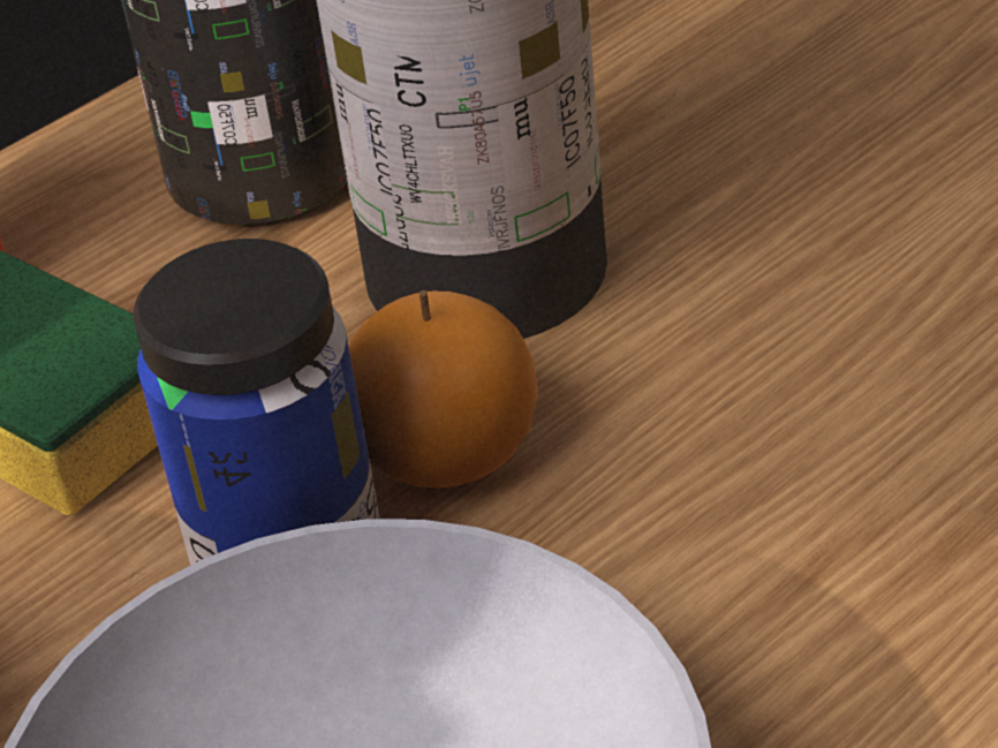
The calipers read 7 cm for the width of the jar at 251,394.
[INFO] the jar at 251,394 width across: 7 cm
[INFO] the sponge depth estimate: 78.8 cm
